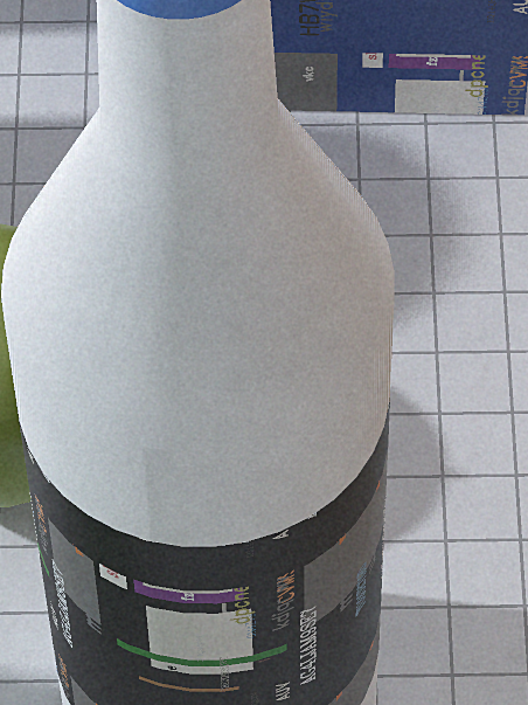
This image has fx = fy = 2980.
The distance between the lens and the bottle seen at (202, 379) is 55 cm.
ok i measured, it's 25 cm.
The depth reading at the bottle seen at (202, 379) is 25 cm.
